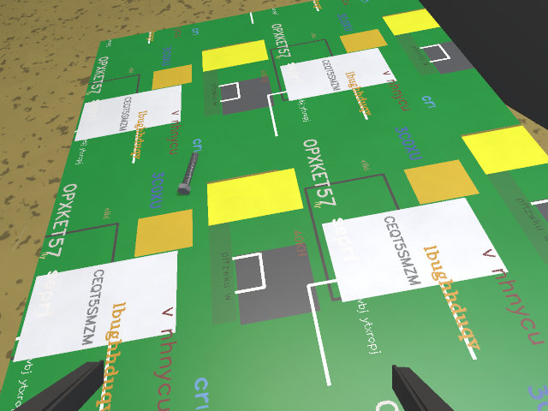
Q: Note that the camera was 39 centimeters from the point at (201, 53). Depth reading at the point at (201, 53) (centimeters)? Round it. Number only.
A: 39
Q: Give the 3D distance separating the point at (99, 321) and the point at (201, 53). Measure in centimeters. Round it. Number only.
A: 27
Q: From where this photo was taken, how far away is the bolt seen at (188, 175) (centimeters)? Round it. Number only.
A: 28
